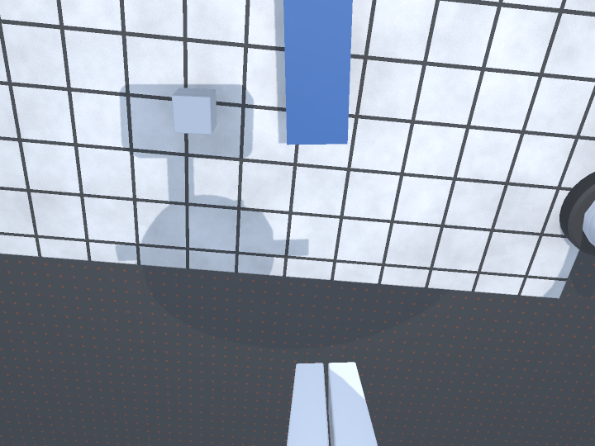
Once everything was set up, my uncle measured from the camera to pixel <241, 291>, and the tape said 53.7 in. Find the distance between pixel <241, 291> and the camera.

Seen from the camera, pixel <241, 291> lies at a depth of 53.7 in.

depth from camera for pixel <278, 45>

The camera sees pixel <278, 45> at a depth of 16.1 in.

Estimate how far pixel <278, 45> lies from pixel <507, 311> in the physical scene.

From pixel <507, 311> to pixel <278, 45> it is 48.5 in.

